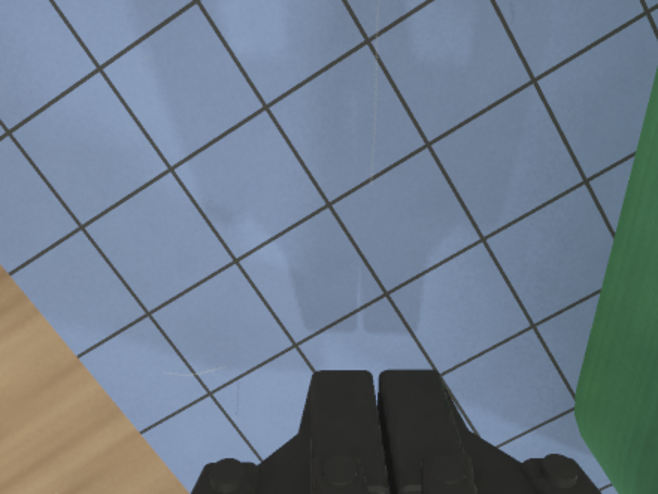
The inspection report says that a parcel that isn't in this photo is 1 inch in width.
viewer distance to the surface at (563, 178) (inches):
4.2
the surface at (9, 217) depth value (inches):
4.4
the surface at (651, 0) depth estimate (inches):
3.8
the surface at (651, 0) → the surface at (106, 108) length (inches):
3.8
